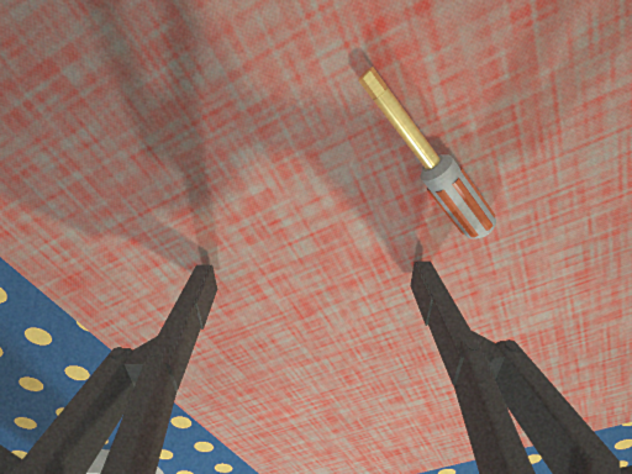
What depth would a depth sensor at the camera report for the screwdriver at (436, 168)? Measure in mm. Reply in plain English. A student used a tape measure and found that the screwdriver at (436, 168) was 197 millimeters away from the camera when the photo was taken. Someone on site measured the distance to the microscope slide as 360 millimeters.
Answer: The stated value is 197 millimeters.
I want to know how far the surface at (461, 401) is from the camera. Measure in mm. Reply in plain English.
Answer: It's 173 millimeters away.
